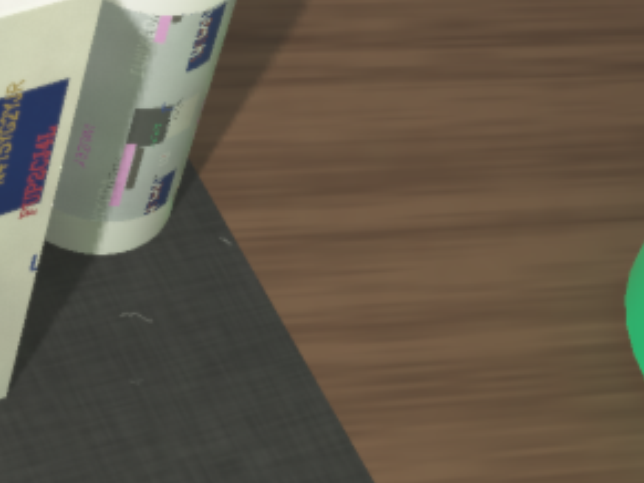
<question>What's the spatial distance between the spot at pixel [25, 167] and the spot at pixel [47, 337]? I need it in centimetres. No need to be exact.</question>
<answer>11</answer>
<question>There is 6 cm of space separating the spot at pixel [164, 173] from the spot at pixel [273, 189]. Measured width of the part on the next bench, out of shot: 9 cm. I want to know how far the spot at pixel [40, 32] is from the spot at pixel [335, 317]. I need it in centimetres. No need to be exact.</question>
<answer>19</answer>
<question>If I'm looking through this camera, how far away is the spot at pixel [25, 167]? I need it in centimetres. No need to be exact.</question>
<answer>51</answer>
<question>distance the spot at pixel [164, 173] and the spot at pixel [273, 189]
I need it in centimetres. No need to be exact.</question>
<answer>6</answer>
